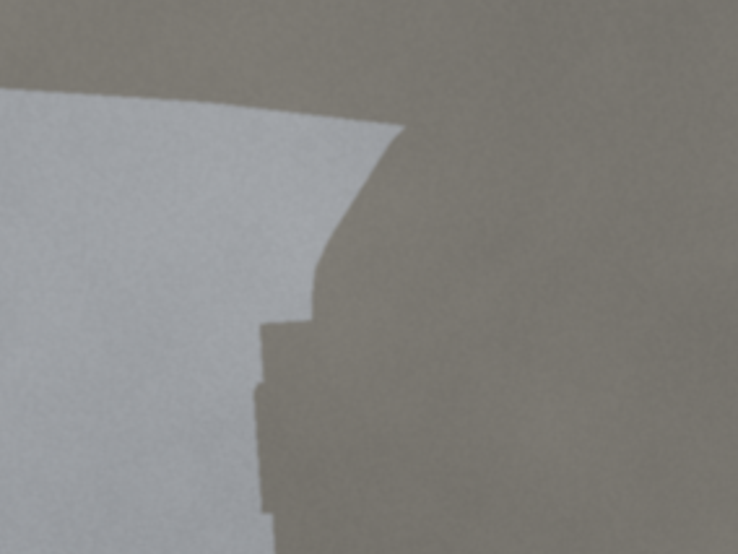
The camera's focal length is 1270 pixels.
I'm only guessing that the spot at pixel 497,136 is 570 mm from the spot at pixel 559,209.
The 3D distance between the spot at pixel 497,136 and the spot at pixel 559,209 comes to 12 mm.
